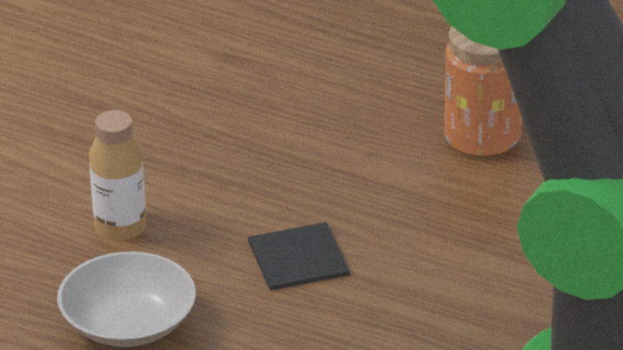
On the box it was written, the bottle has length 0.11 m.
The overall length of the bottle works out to 0.11 m.
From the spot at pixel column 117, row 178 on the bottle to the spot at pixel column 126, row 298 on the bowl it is 0.1 m.
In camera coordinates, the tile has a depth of 2.58 m.
